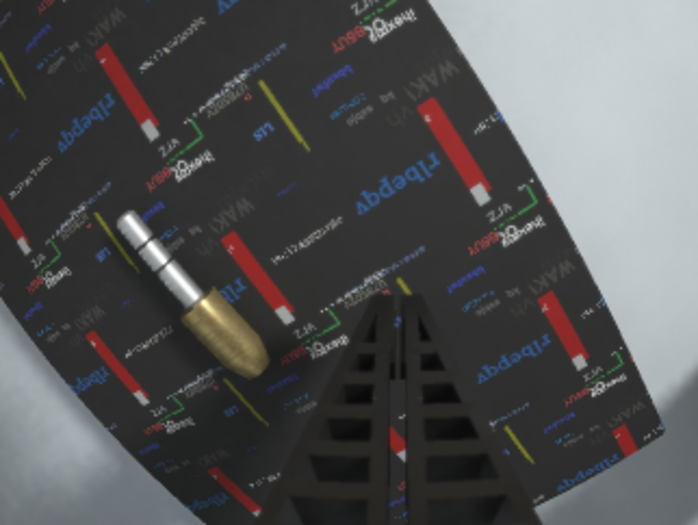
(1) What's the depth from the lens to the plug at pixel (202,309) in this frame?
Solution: ~0.127 meters
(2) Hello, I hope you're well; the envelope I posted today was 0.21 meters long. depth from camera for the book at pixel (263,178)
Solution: ~0.126 meters
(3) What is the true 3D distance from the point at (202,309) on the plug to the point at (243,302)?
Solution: ~0.014 meters
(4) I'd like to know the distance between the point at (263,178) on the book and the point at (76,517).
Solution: ~0.218 meters
